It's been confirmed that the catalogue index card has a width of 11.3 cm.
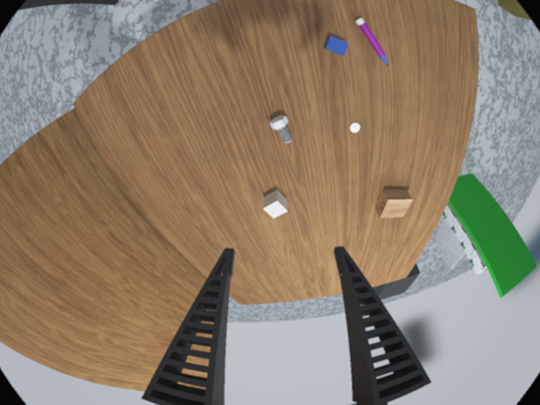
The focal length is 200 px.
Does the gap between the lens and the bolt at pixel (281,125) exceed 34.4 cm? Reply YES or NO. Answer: NO.
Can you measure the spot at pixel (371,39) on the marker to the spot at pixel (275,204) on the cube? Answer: 34.7 cm.
